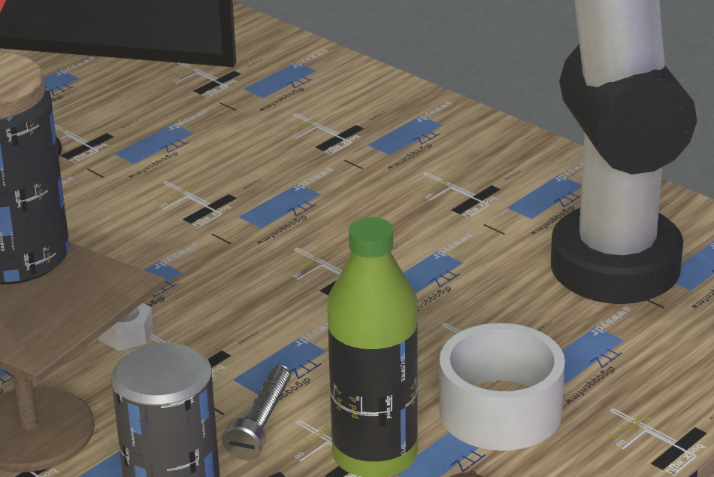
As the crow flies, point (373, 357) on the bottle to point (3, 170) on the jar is 28cm.
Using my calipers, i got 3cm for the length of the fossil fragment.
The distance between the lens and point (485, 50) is 360cm.
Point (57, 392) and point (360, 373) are 26cm apart.
